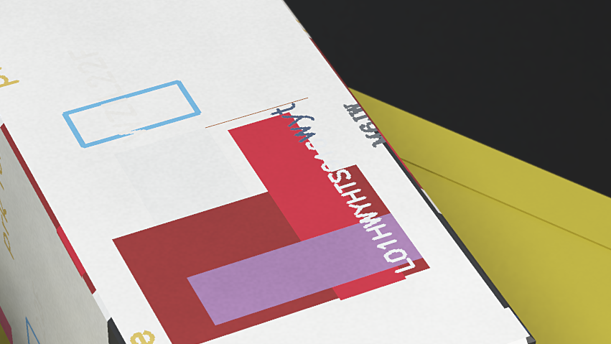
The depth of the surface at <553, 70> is 2.533 m.
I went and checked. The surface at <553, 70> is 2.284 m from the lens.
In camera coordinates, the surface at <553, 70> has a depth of 2.284 m.
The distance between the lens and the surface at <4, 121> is 0.359 m.
